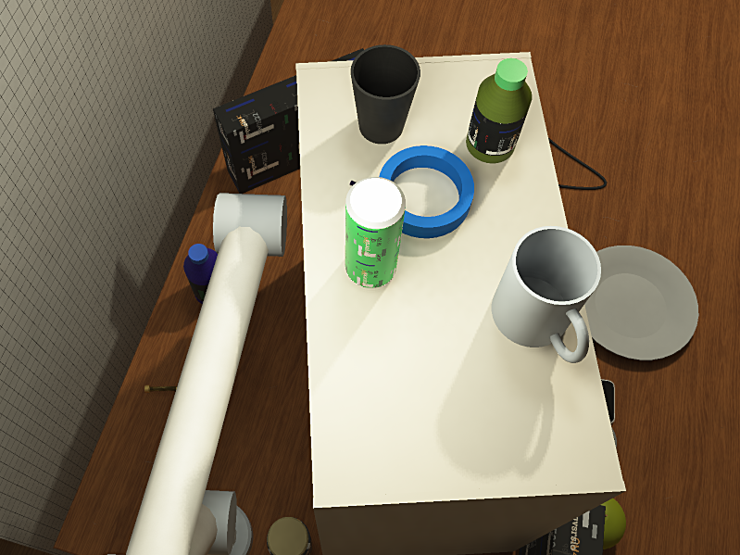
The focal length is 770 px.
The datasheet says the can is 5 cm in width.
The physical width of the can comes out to 5 cm.
